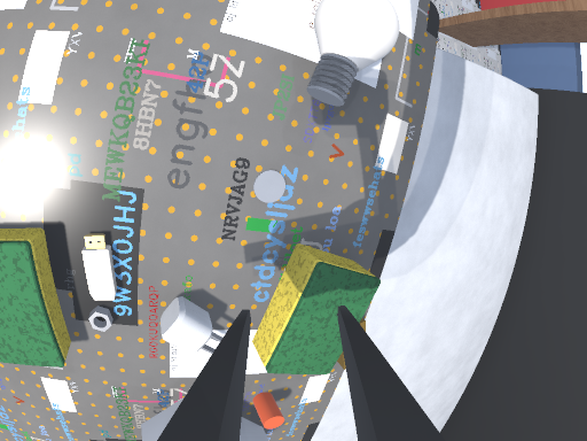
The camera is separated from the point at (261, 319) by 234 millimetres.
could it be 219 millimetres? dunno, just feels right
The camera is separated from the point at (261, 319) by 234 millimetres.
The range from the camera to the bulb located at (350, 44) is 148 millimetres.
